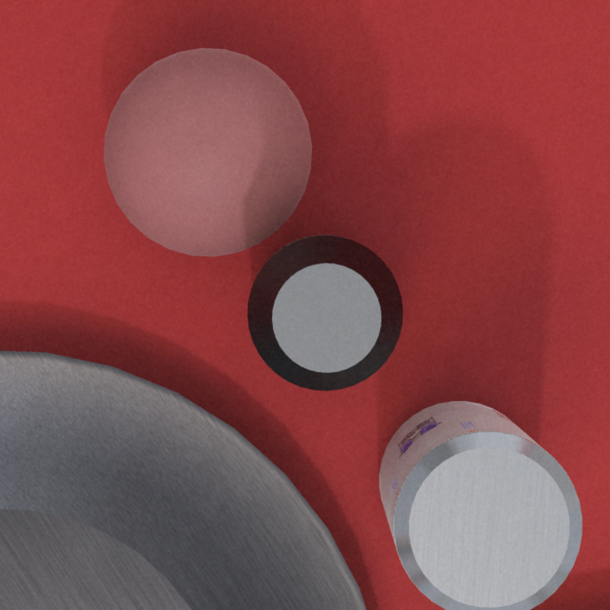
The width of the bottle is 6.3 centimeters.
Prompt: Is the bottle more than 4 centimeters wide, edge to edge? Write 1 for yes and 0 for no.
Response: 1

